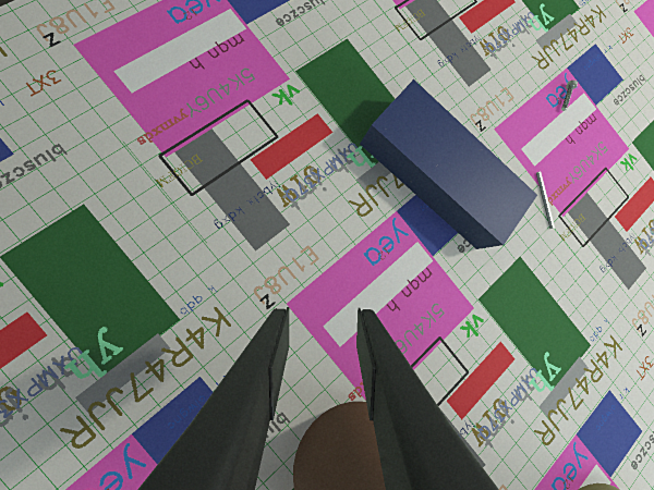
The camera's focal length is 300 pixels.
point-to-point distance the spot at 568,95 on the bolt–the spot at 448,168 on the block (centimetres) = 16
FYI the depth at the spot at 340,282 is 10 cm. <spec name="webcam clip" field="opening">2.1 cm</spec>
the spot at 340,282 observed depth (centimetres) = 10
